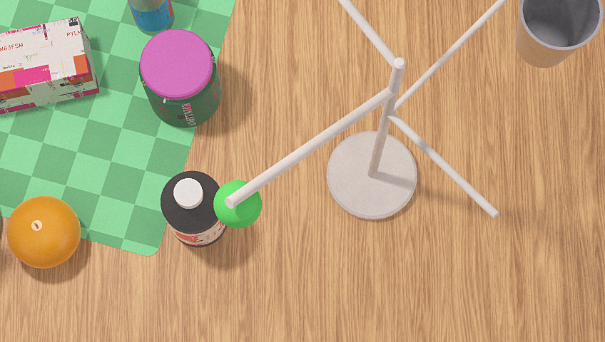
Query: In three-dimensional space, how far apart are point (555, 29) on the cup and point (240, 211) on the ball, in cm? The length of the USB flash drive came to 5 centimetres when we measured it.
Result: 45 centimetres
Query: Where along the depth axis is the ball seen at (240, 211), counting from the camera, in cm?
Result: 97 centimetres
